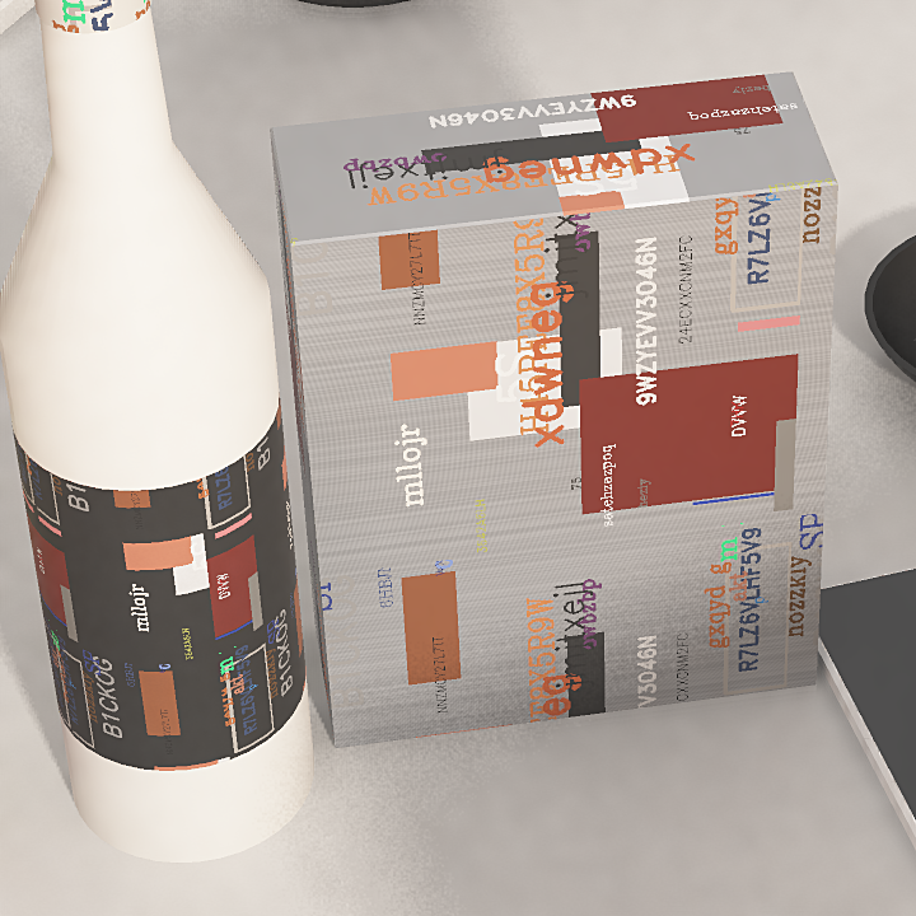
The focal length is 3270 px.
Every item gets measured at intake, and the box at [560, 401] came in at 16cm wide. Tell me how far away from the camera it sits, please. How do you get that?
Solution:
Real size = 16.0 cm (your figure)
Endpoints: (297, 438), (829, 381)
Size in pixels = √((829 - 297)² + (438 - 381)²) = 535 px
Depth = focal length · real size / size in pixels = 3270 · 16.0 / 535 = 97.8 cm
